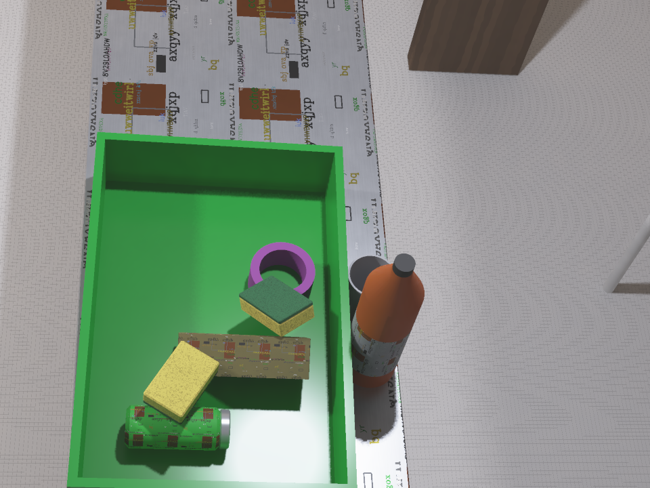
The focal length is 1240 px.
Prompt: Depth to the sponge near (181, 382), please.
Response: around 1.8 meters

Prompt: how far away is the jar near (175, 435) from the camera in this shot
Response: around 1.82 meters

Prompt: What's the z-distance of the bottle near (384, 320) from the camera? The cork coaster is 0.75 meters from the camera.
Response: around 1.78 meters

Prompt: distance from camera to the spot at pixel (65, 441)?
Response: around 2.65 meters

